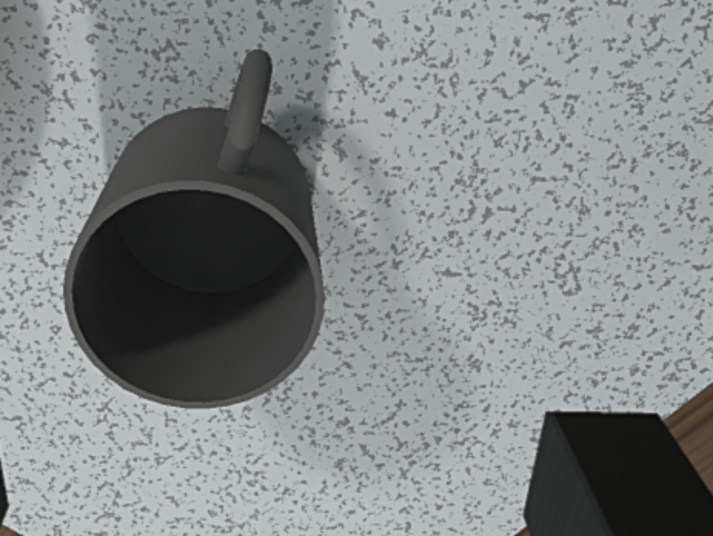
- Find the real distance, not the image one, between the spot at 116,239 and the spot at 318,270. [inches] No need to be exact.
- 5 in
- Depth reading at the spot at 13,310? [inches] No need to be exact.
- 14 in
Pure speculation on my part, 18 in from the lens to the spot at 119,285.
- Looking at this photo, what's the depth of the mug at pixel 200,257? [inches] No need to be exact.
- 14 in
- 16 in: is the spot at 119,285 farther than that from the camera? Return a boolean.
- false
